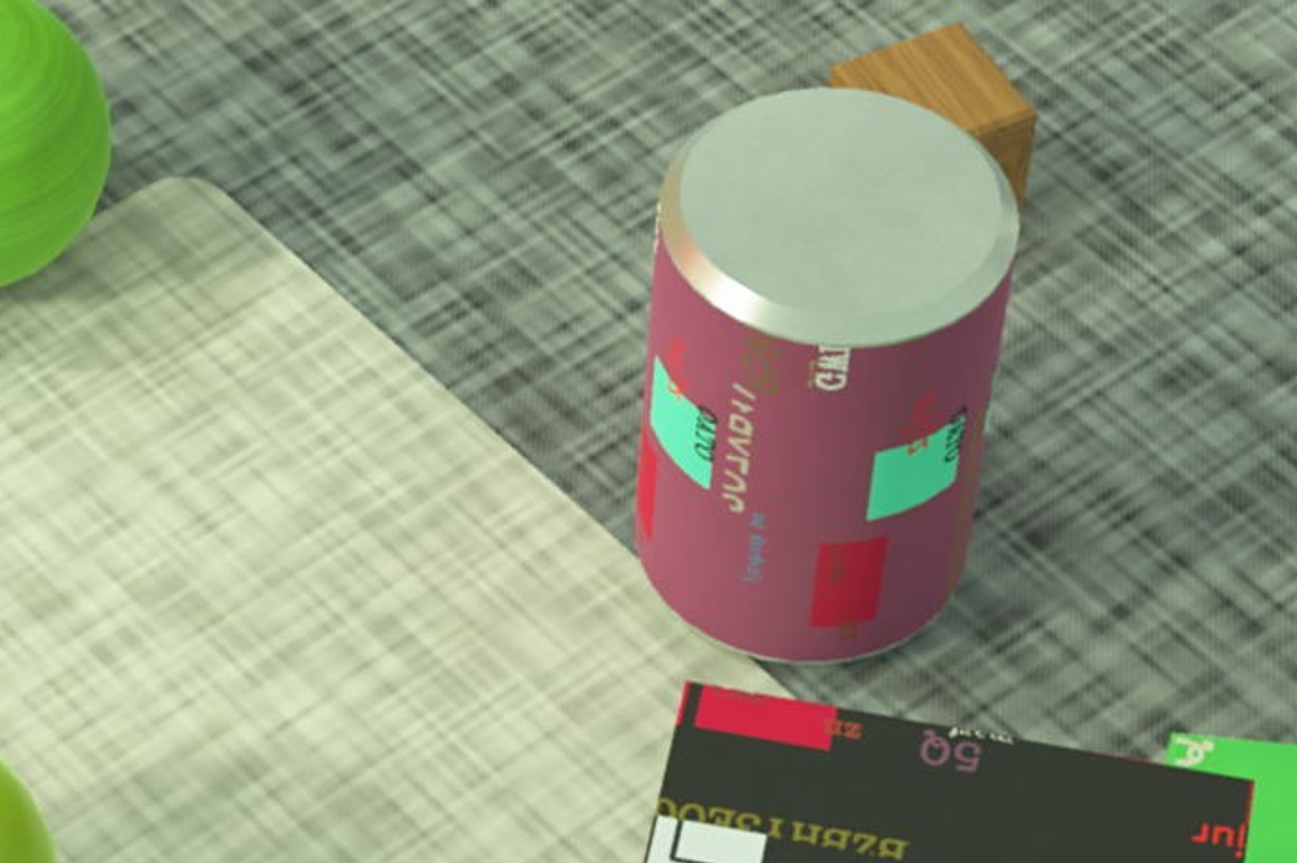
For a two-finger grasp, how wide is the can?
Looks like 7.2 cm.
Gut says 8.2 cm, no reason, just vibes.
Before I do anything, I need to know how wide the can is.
Just about 7.2 cm.
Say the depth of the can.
Around 91.8 cm.
